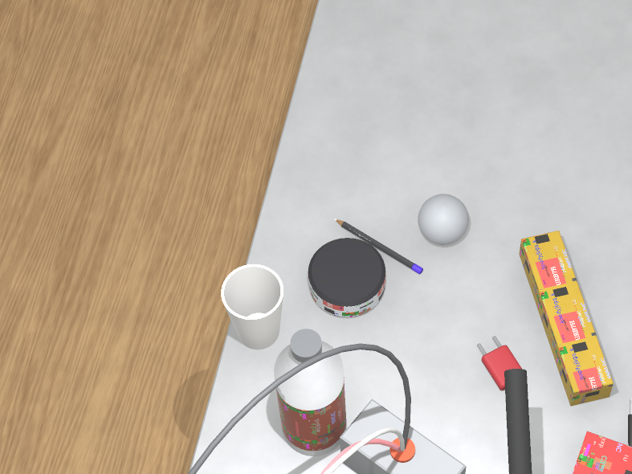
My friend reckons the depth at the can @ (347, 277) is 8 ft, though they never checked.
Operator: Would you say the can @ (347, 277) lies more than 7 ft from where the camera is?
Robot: no
